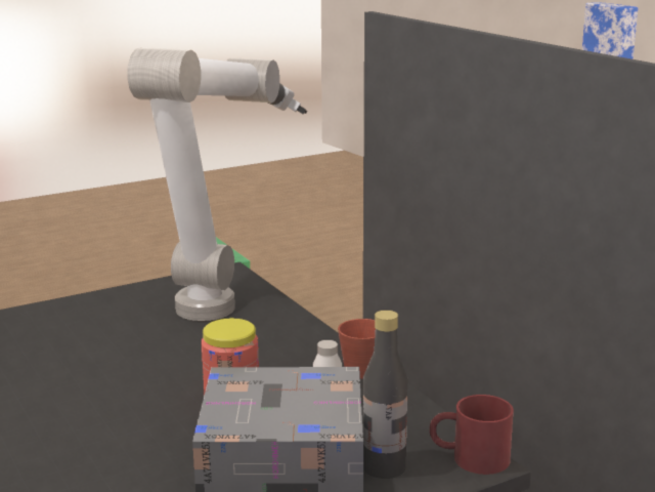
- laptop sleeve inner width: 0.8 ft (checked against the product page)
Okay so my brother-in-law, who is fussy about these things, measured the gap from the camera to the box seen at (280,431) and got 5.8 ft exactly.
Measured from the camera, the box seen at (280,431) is 5.8 ft away.
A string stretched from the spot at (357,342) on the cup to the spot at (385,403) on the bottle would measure 1.3 ft.
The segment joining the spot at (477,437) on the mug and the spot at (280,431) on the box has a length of 1.2 ft.
